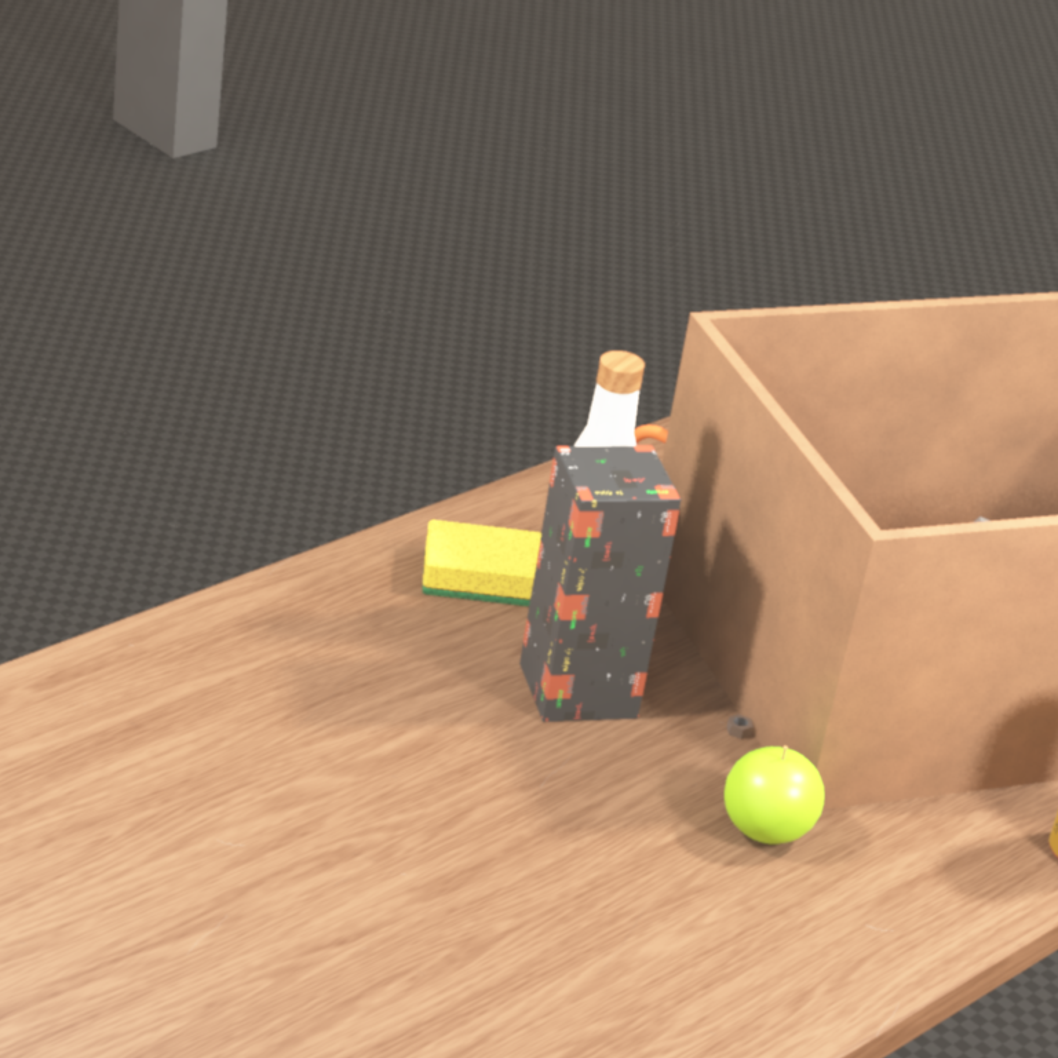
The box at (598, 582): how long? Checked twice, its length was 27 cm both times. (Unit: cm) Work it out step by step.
Actual size ~ 27.0 cm (your figure)
So the length is 27.0 cm.
